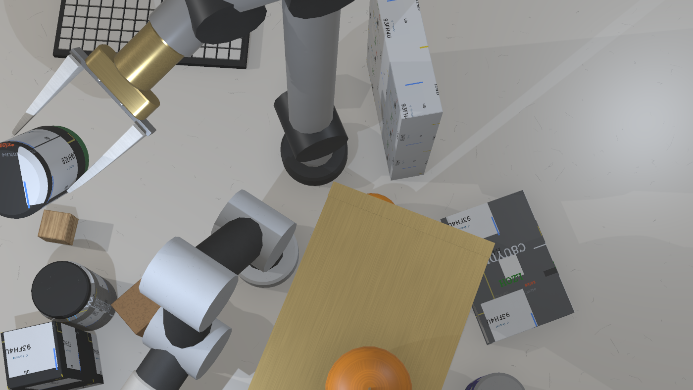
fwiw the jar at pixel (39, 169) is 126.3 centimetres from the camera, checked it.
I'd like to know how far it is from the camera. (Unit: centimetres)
126.3 centimetres
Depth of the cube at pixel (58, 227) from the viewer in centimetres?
~176.3 centimetres
